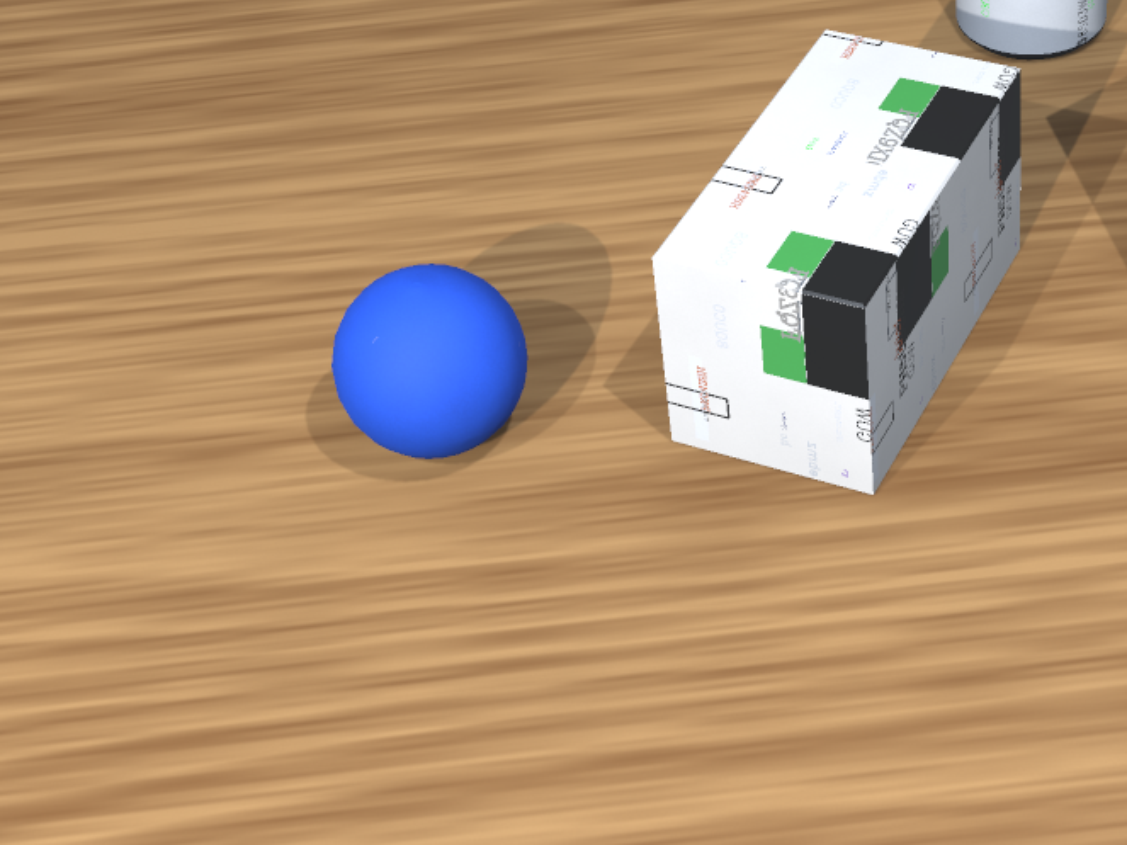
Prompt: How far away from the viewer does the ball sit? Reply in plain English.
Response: The z-distance from the camera to the ball is 0.736 m.

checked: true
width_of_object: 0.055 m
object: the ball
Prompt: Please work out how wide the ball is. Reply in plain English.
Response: In reality, the ball is 0.055 m wide.

